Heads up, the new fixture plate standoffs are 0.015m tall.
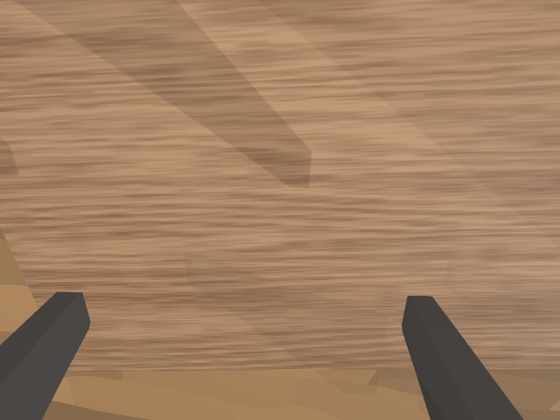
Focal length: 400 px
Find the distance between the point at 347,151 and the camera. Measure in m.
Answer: About 0.138m from the camera.
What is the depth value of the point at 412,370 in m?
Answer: That's 0.191m.
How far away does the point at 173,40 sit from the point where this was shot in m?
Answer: Approximately 0.122m.
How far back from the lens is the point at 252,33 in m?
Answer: 0.12m, roughly.
